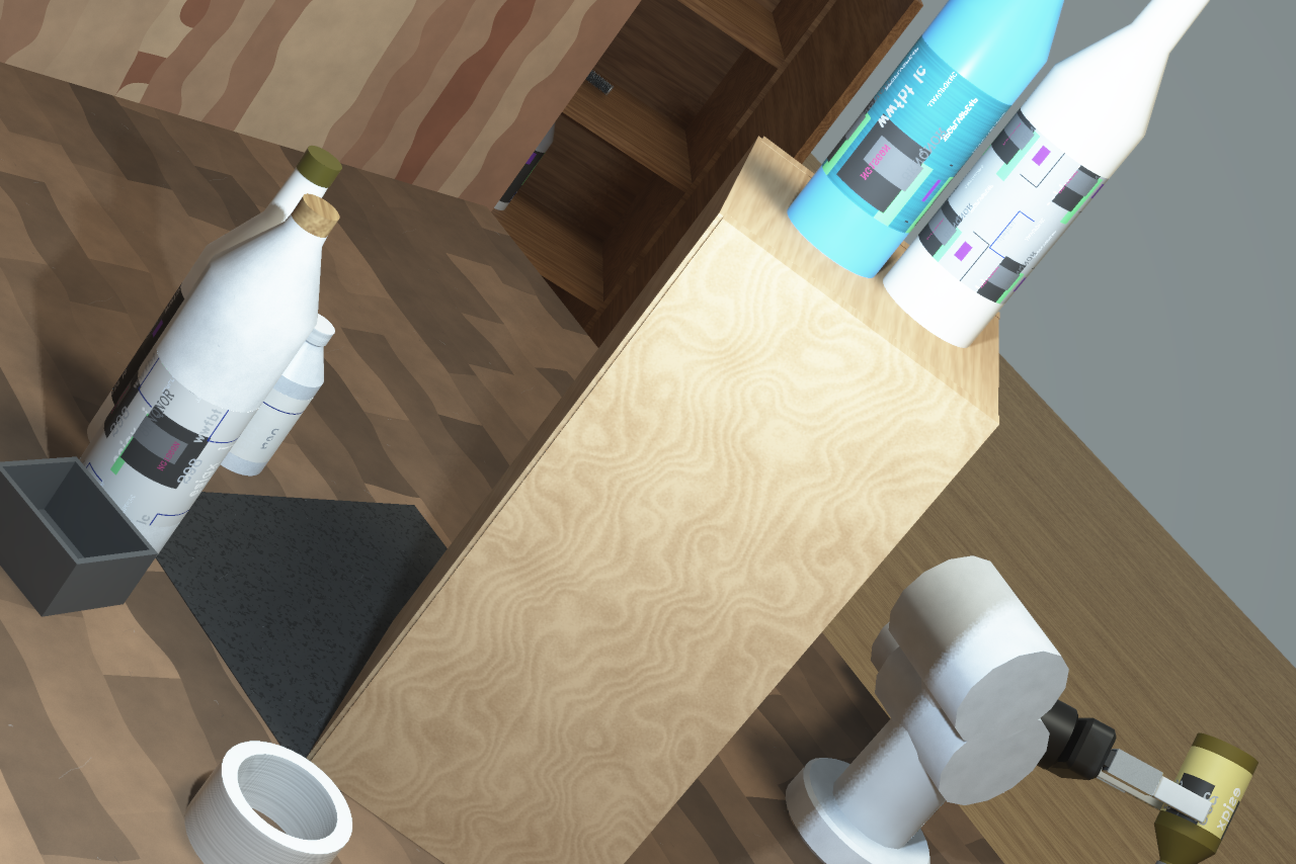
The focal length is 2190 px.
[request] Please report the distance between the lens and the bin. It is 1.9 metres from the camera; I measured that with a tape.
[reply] 1.9 metres
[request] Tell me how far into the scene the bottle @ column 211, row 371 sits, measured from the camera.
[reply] approximately 1.84 metres
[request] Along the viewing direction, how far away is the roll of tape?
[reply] approximately 1.77 metres
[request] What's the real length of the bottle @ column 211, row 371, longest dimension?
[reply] approximately 0.32 metres
